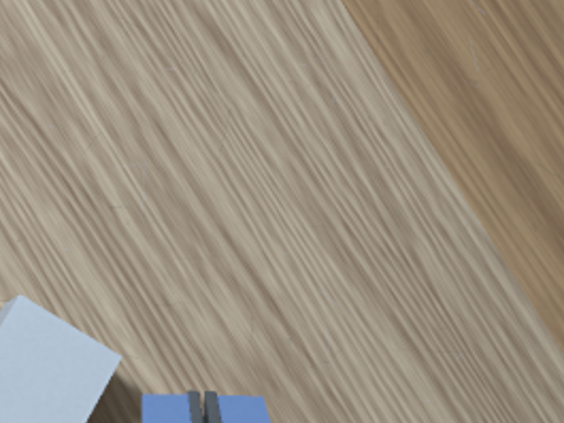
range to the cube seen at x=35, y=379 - 20.8 cm
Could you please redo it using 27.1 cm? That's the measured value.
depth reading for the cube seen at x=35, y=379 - 27.1 cm
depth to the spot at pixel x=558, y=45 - 44.5 cm
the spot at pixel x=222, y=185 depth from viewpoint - 35.6 cm
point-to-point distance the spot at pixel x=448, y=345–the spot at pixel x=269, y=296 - 8.5 cm
